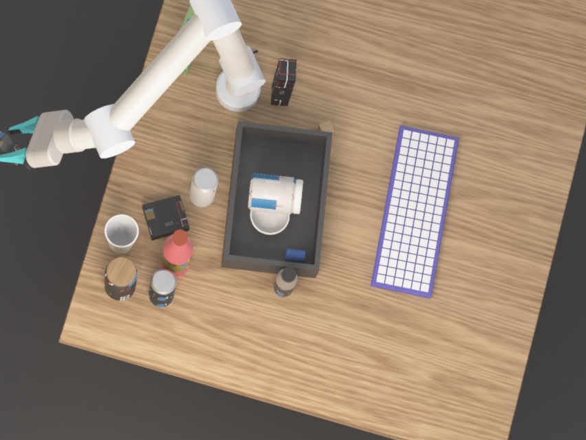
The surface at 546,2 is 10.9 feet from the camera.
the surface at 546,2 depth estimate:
10.9 feet.
